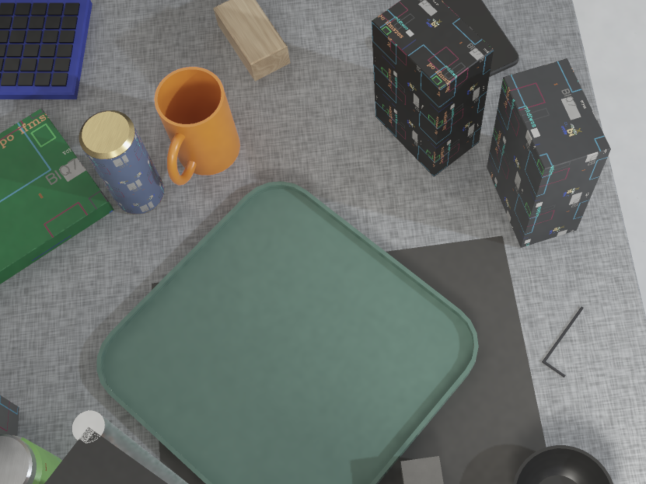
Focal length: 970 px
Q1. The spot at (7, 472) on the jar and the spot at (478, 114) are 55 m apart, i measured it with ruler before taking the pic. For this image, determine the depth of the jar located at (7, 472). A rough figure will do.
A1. 84cm

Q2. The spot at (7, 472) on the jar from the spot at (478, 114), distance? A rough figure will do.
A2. About 55cm, going by the photo. Is 55 m a typo?

